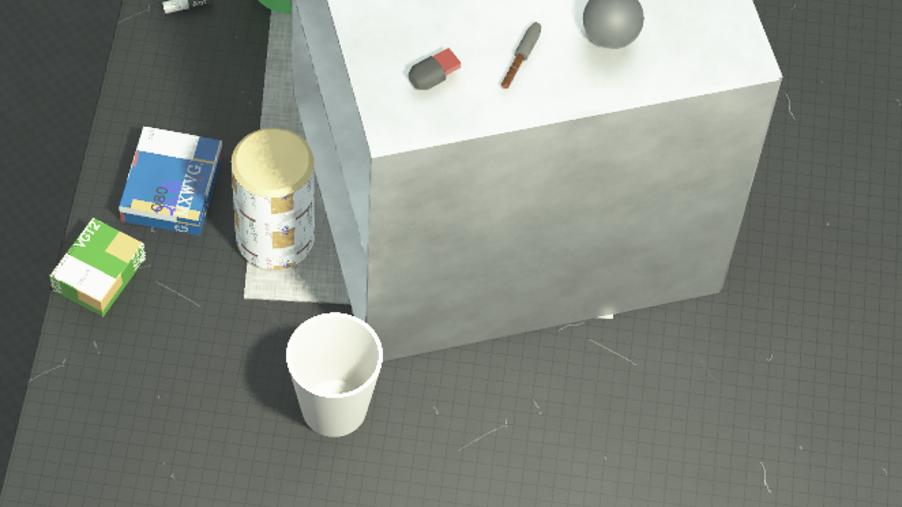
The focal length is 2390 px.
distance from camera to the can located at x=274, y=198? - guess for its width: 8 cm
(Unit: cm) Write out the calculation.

Actual size ≈ 6.4 cm
Edge pixels: (233, 198), (314, 198)
Apparent size = 314 - 233 = 81 px
Distance from the camera = focal length * actual size / apparent size = 2390 * 6.4 / 81 = 188.8 cm
